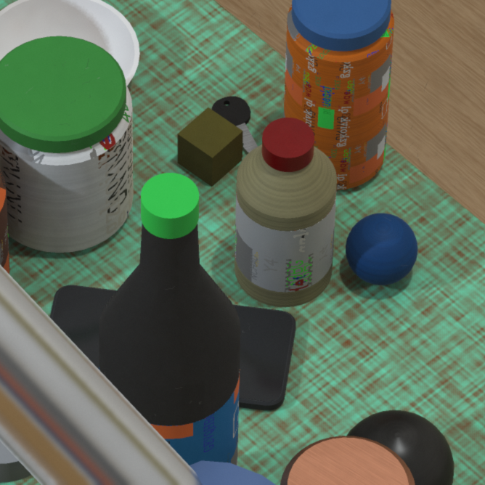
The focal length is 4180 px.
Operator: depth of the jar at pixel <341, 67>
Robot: 2.43 m from the camera.
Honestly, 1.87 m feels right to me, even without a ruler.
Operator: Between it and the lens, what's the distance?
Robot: About 2.43 m.
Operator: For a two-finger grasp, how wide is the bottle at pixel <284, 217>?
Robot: It's about 0.06 m across.
